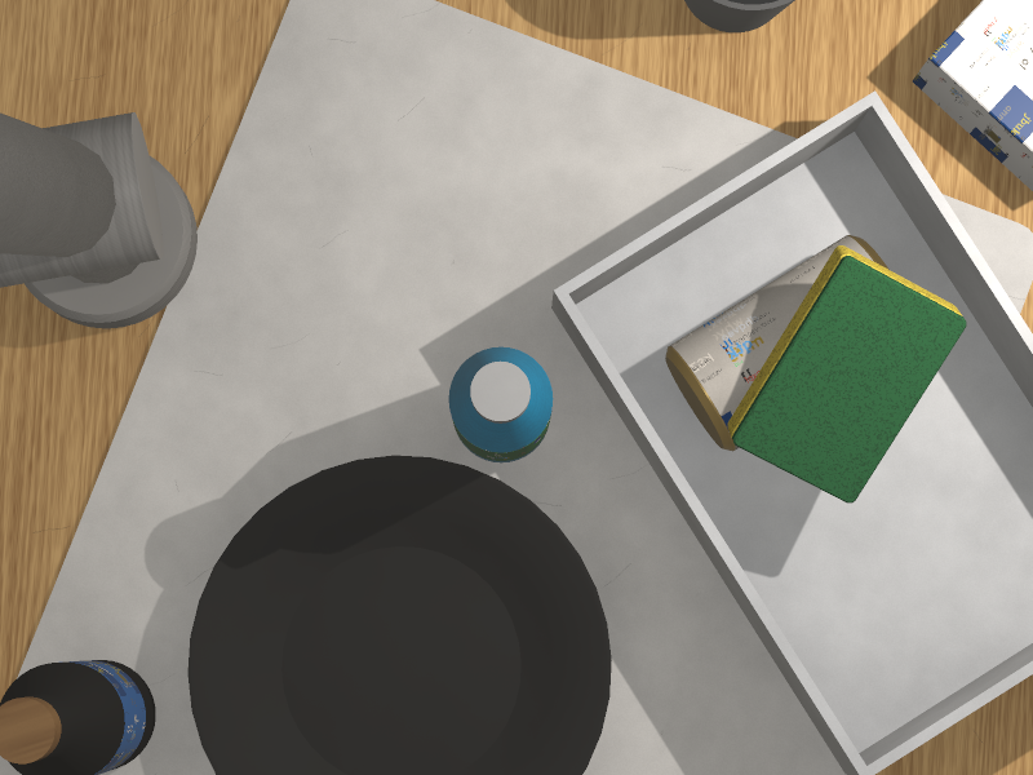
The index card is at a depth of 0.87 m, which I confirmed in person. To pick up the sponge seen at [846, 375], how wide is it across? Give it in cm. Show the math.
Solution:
Depth ≈ 136.2 cm
Edges: (781, 336), (909, 415)
Span in the image = √((909 - 781)² + (415 - 336)²) = 150 px
Focal length ≈ 2640 px
Physical span = depth × span in the image / focal length = 136.2 × 150 / 2640 = 7.7 cm
